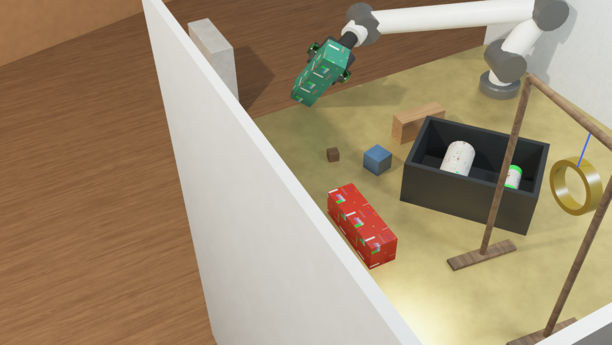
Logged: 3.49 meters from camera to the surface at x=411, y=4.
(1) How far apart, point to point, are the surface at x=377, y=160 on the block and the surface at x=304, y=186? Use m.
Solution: Straight line: 0.16 meters.
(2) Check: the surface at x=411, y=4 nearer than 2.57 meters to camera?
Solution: No.
